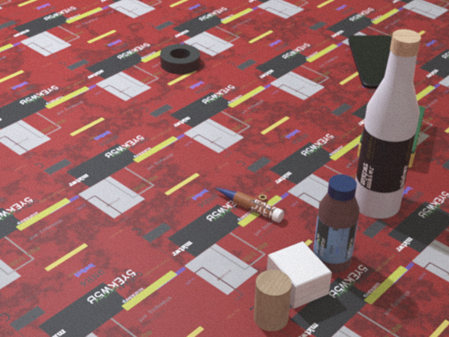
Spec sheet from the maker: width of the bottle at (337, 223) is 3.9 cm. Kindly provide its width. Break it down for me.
Physical size ≈ 3.9 cm (as stated)
Answer: 3.9 cm
